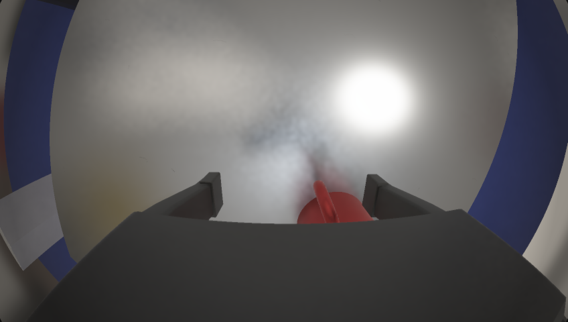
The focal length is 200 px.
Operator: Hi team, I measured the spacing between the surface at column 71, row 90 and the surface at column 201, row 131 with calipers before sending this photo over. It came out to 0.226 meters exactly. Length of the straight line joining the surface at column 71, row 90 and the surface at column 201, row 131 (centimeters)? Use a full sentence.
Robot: The segment joining the surface at column 71, row 90 and the surface at column 201, row 131 has a length of 22.6 cm.
